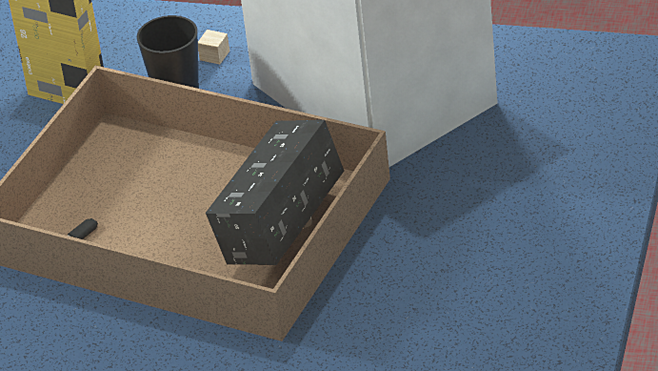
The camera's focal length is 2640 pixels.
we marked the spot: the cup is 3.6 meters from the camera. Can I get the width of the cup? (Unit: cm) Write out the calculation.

Distance = 360.0 cm (your figure)
Endpoints: (141, 52), (197, 51)
Size in pixels = sqrt((197 - 141)^2 + (52 - 51)^2) = 56 px
True size = distance * size in pixels / focal length = 360.0 * 56 / 2640 = 7.6 cm
